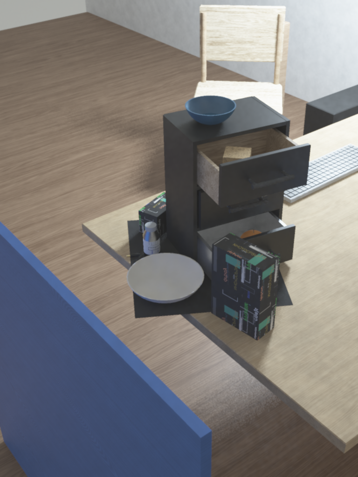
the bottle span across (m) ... 0.04
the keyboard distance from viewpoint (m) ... 2.12
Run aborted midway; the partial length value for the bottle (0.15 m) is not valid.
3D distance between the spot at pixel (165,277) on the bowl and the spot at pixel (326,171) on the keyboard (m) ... 0.73
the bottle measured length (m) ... 0.09
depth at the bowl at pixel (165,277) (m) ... 1.7
